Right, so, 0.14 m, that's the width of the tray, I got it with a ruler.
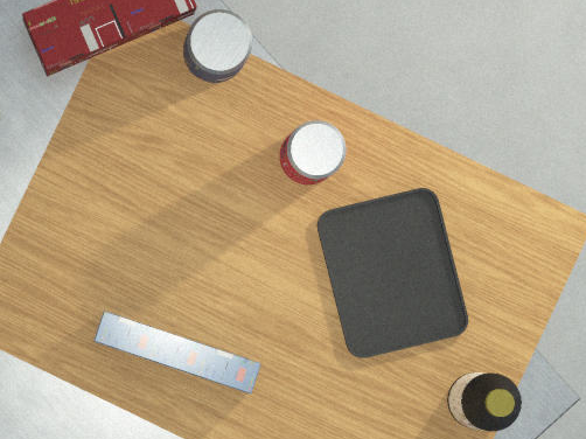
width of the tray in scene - 0.14 m
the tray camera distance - 3.32 m
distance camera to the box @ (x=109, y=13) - 3.28 m
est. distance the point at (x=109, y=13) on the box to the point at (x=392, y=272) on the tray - 0.43 m
